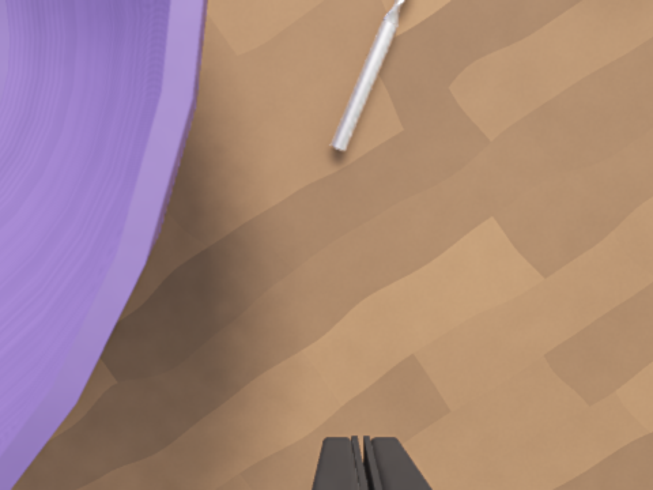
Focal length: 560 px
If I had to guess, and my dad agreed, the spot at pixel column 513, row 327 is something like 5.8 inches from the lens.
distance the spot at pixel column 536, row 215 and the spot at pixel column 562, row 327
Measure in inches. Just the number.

1

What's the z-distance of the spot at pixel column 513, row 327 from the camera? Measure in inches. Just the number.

5.1

